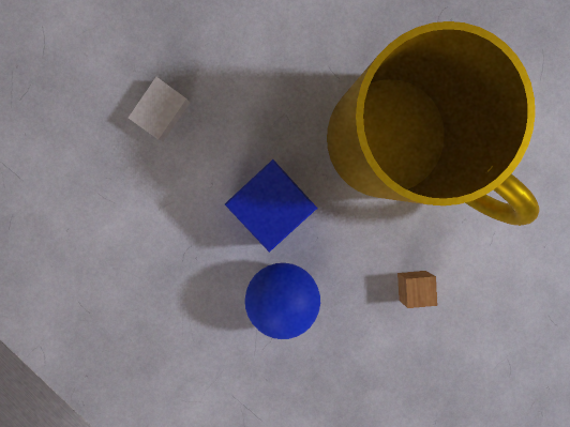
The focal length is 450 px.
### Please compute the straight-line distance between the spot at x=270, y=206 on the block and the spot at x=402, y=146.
around 9 centimeters

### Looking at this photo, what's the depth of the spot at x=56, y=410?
around 89 centimeters

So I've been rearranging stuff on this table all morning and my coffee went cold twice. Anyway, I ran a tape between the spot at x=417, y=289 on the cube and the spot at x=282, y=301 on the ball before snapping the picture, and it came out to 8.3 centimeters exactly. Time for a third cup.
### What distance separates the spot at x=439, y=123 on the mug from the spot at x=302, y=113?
around 8.1 centimeters

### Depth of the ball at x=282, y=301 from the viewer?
around 23.4 centimeters

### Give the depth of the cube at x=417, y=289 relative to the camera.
around 26.1 centimeters

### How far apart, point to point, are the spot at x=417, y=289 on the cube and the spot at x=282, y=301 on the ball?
8.3 centimeters

